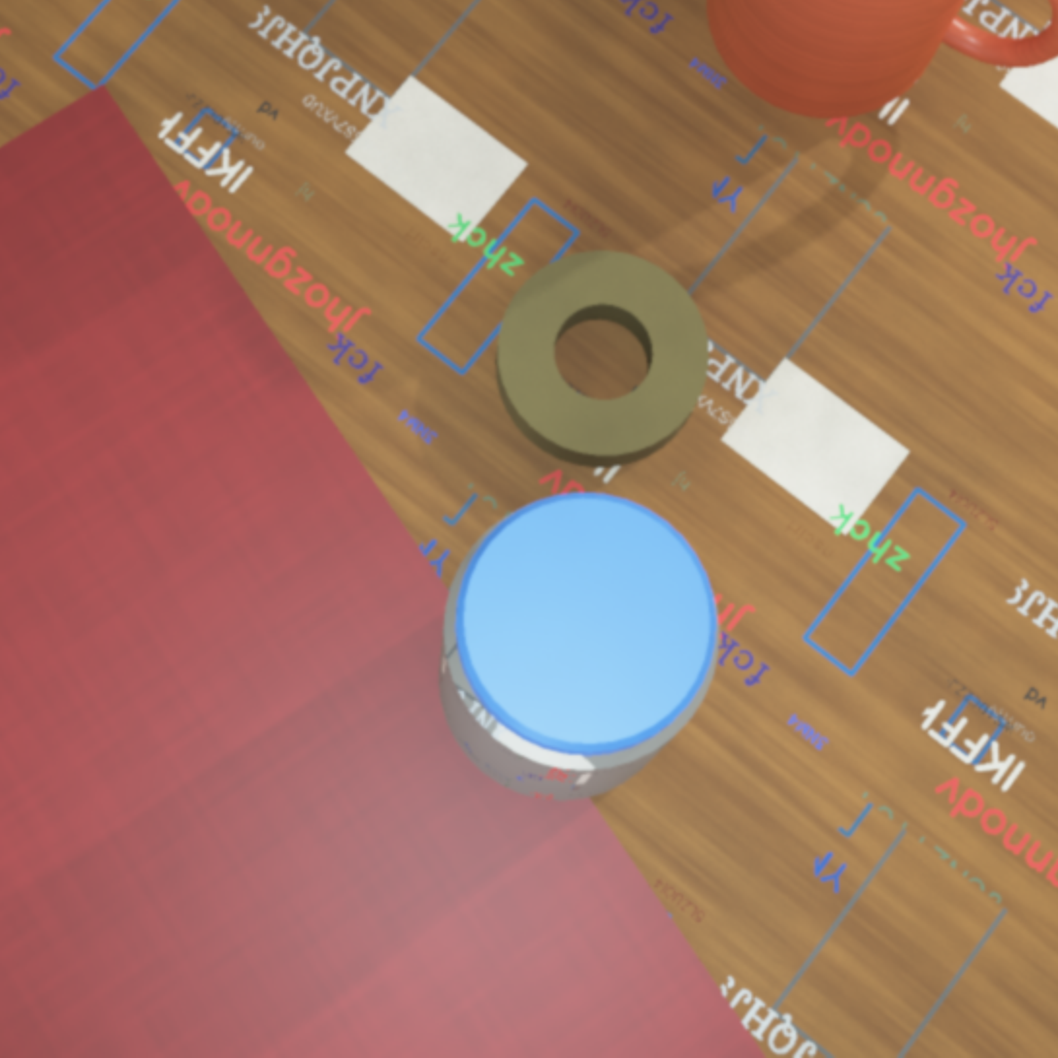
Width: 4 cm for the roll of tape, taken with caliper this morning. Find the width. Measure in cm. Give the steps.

Real size = 4.0 cm (your figure)
So the width is 4.0 cm.
